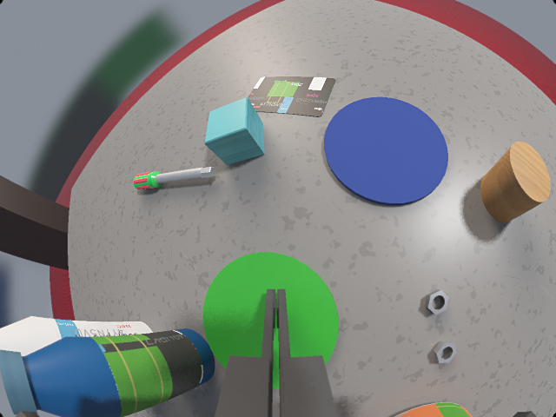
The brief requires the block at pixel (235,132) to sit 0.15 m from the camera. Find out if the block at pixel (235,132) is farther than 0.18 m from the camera No
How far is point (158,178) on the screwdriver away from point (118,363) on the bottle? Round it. Just about 0.17 m.
